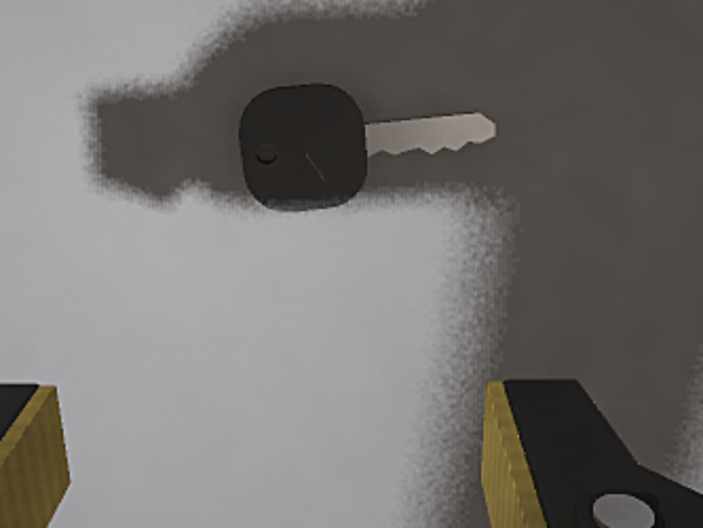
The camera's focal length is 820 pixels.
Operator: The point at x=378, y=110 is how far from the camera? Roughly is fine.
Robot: 16 centimeters
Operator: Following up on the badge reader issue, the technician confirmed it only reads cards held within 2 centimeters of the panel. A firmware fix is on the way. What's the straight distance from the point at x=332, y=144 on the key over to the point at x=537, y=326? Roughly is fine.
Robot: 6 centimeters
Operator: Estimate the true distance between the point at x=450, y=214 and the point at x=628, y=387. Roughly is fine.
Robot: 6 centimeters
